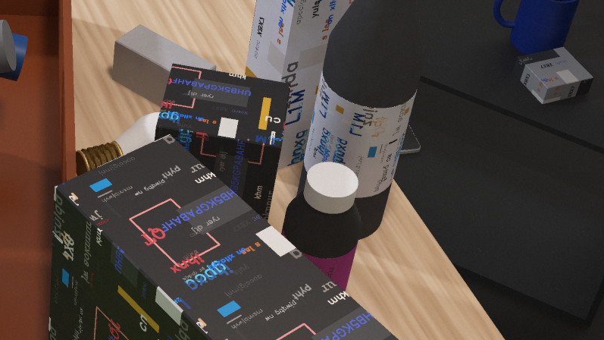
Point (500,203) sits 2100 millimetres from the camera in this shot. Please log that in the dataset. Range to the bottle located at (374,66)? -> roughly 776 millimetres
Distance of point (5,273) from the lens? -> roughly 800 millimetres
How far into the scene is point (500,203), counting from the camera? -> 2100 millimetres
